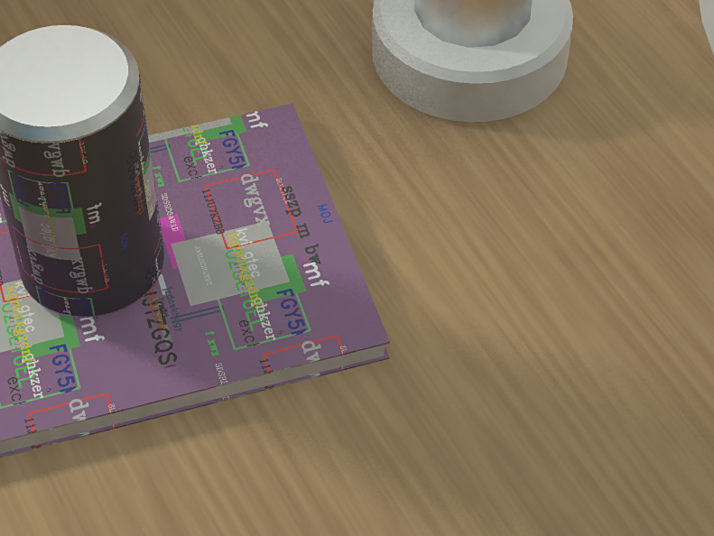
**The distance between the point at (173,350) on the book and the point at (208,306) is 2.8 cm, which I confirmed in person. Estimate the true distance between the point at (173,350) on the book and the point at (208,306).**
I'll go with the given 2.8 cm.

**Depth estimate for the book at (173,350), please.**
That's 71.8 cm.

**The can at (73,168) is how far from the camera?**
It's 65 cm away.

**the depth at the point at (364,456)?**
Depth: 70 cm.

